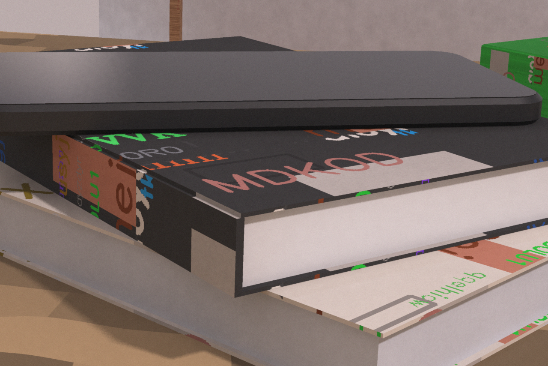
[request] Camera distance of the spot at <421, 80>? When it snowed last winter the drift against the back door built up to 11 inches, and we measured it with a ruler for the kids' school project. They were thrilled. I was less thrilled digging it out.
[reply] Close to 13.3 inches.
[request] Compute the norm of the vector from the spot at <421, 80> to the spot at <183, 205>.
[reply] 4.4 inches or so.
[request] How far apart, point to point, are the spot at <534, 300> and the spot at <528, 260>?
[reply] It comes to 0.5 inches.
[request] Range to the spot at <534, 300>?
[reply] The depth is 10.9 inches.
